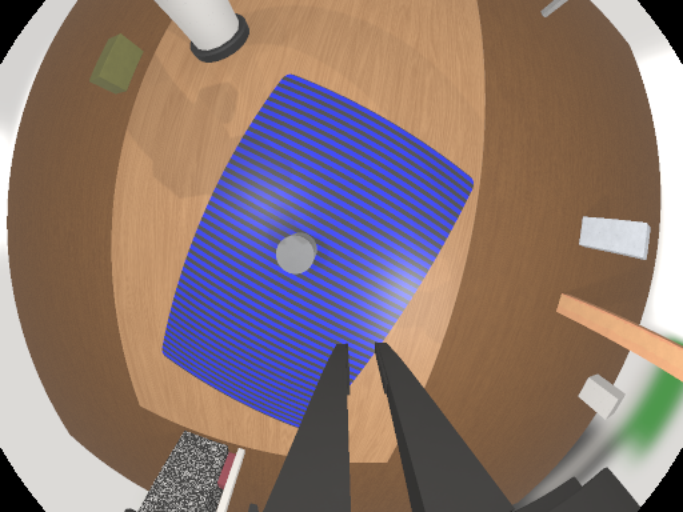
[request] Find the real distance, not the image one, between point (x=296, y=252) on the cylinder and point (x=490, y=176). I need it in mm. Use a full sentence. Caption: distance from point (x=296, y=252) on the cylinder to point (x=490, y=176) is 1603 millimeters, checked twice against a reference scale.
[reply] Measured in 3D, the distance from point (x=296, y=252) on the cylinder to point (x=490, y=176) is 1603 millimeters.
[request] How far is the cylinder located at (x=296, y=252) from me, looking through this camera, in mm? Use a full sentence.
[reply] Relative to the camera, the cylinder located at (x=296, y=252) sits at a depth of 309 millimeters.
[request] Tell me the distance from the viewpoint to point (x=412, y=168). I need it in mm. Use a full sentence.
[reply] The range from the camera to point (x=412, y=168) is 348 millimeters.
